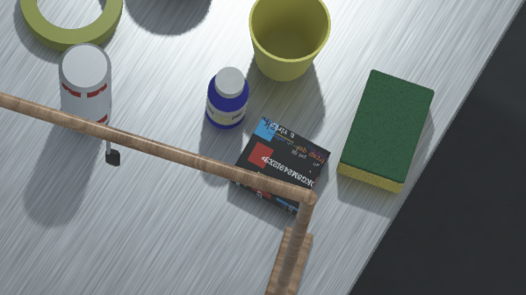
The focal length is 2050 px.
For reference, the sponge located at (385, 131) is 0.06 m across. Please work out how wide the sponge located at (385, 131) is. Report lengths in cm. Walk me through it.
Physical size = 6.0 cm (from the question)
So the width is 6.0 cm.
